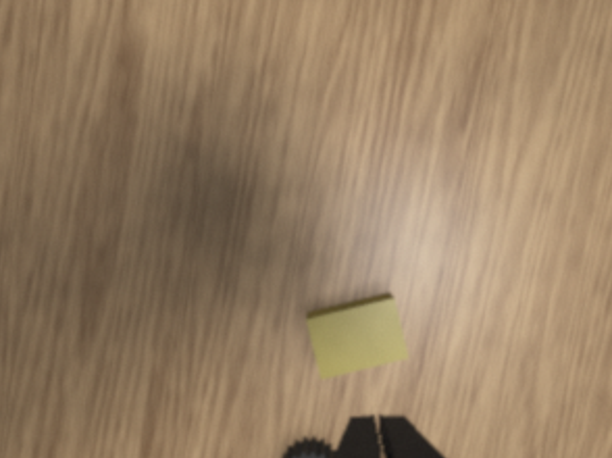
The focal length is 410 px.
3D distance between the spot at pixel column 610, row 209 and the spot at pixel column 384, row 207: 12 centimetres
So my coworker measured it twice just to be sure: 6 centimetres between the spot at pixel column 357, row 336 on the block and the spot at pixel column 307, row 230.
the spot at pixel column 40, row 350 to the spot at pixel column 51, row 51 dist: 15 centimetres
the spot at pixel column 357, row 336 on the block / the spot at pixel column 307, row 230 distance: 6 centimetres
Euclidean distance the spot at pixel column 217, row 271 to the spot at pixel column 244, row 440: 9 centimetres
